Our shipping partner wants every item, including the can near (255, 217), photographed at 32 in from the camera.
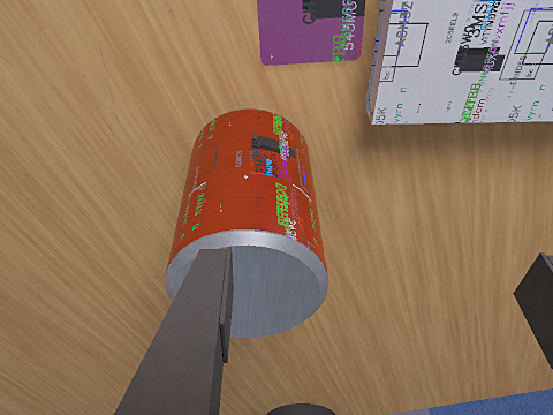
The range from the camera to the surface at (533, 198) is 12 in.
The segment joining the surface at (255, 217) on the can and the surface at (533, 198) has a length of 9 in.
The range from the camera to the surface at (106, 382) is 18.1 in.
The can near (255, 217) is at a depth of 7 in.
